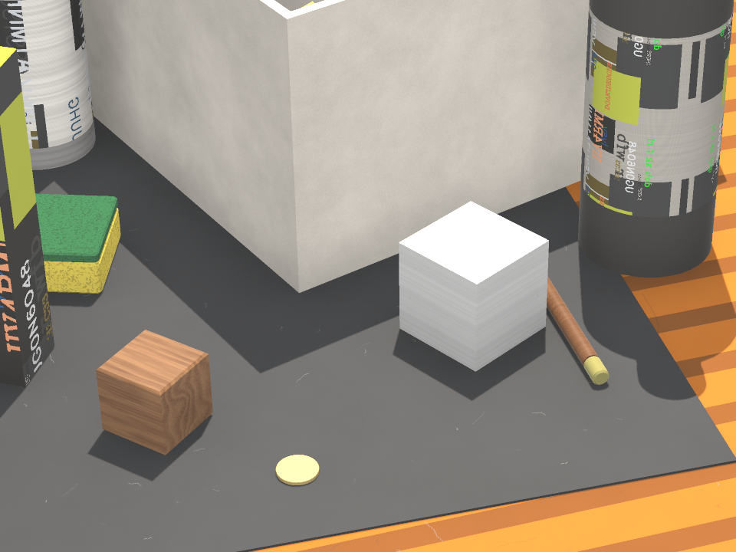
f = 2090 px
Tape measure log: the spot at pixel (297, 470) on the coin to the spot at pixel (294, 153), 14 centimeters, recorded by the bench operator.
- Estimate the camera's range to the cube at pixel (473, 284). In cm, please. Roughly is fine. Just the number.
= 84
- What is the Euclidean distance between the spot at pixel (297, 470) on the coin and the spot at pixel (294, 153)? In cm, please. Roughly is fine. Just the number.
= 14
